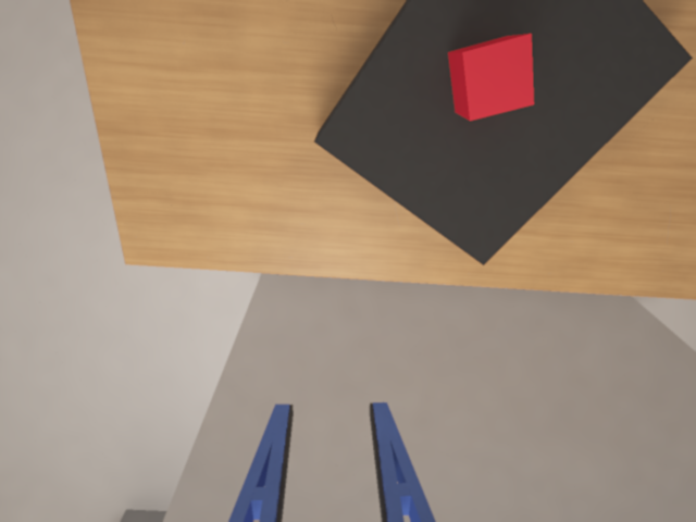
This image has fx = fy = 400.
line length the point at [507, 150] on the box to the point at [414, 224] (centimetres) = 9.3
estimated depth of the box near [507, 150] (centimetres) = 26.4
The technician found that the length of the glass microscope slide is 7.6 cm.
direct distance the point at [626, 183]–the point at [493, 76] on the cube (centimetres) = 17.8
